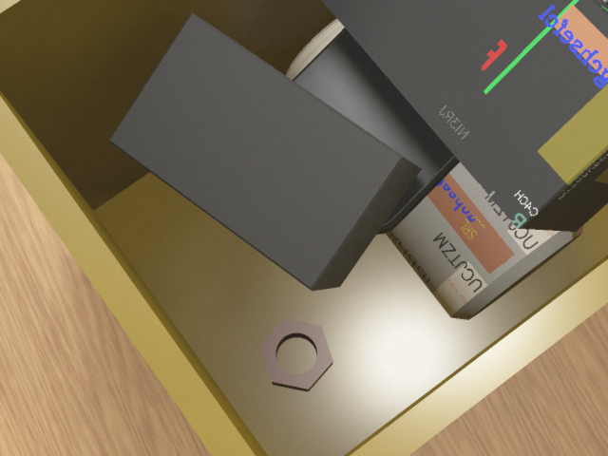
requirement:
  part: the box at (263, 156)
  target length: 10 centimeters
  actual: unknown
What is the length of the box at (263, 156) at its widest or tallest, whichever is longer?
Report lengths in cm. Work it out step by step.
Depth ≈ 37.8 cm
Opposite edges: (148, 80), (374, 235)
Size in the image = √((374 - 148)² + (235 - 80)²) = 274 px
Focal length ≈ 1020 px
Physical size = depth × size in the image / focal length = 37.8 × 274 / 1020 = 10.2 cm
